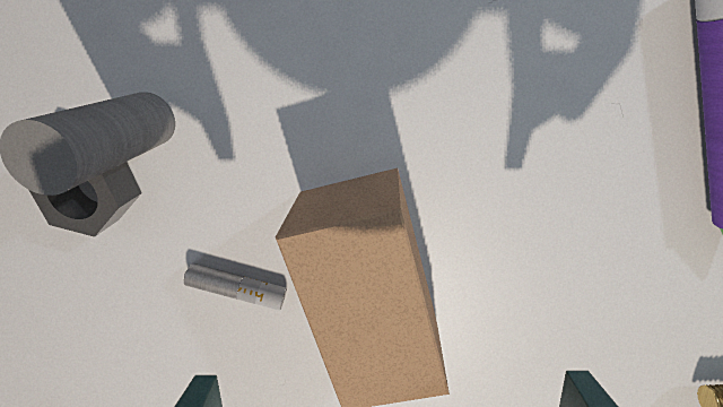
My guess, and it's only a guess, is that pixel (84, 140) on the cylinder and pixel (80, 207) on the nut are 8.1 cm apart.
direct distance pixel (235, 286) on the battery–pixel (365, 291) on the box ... 7.2 cm
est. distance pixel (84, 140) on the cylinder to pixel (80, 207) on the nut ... 7.2 cm
